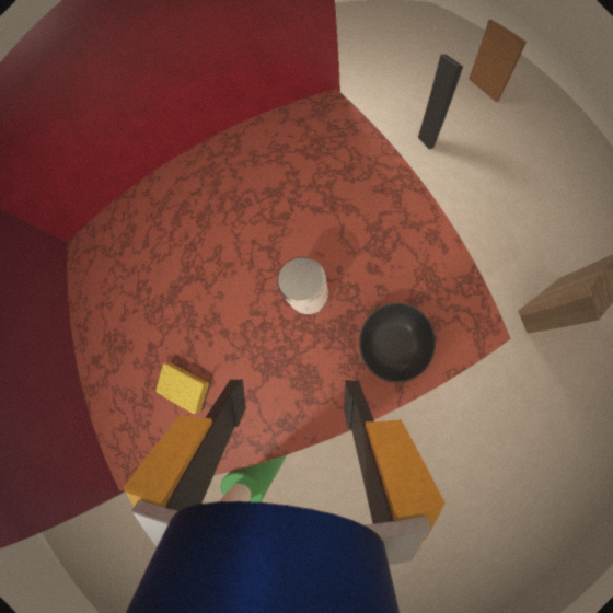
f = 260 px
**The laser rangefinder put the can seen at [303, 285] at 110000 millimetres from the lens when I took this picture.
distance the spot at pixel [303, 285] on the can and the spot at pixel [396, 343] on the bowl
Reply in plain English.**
They're about 207 millimetres apart.

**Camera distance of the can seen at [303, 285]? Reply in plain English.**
110000 millimetres can't be right. It looks like about 384 millimetres.

